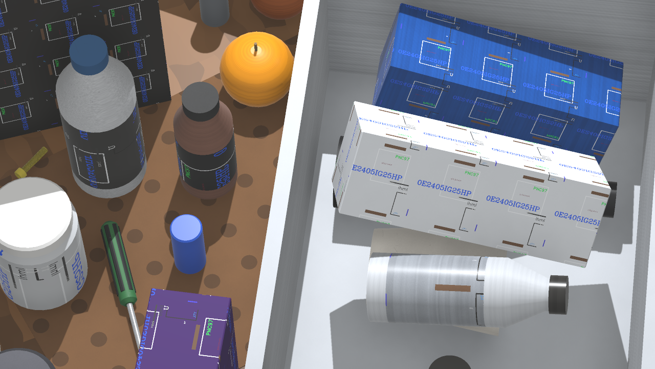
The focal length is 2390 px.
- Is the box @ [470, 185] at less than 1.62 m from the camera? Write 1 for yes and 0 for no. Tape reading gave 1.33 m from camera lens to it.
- 1
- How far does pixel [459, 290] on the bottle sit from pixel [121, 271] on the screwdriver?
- about 0.22 m
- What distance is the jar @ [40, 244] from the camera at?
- about 1.36 m
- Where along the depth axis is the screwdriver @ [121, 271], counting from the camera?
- about 1.43 m
